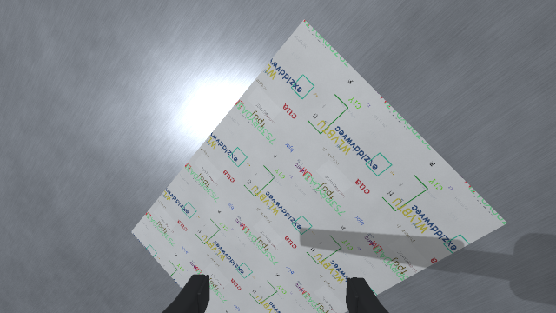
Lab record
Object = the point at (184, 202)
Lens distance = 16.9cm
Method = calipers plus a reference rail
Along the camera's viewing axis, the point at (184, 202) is 16.9cm out.
